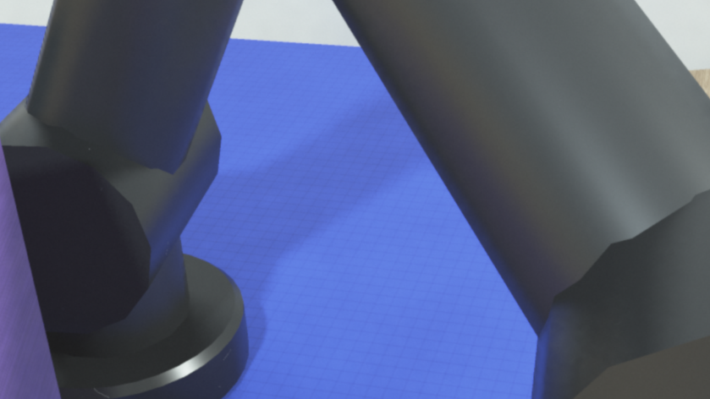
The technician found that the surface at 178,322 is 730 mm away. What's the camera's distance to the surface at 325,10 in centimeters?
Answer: 349.8 cm.
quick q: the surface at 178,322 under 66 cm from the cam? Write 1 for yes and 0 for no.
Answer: 0
